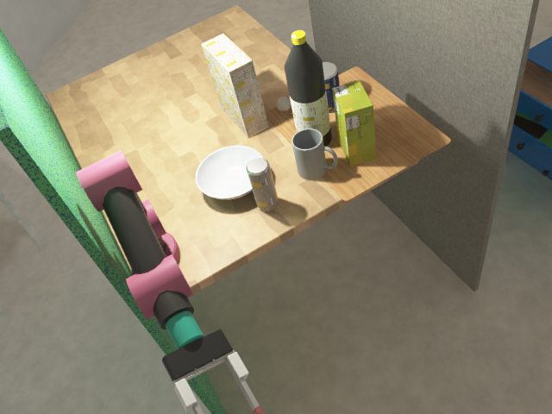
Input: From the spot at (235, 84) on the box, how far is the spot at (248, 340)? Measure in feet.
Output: 4 ft.
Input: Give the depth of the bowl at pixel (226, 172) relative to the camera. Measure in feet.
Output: 5 ft.
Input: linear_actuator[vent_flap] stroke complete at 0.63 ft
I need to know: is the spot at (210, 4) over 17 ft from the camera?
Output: No.
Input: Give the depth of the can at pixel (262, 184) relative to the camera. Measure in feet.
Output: 4 ft.
